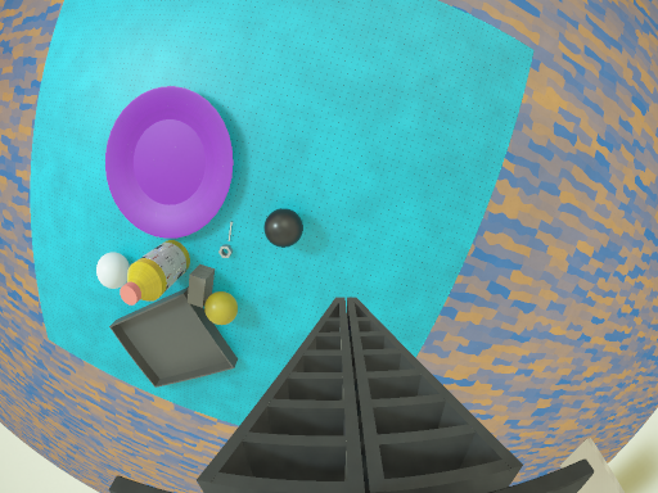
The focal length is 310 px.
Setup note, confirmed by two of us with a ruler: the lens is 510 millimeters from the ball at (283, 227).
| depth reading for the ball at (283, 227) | 510 millimeters. |
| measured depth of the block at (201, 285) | 566 millimeters. |
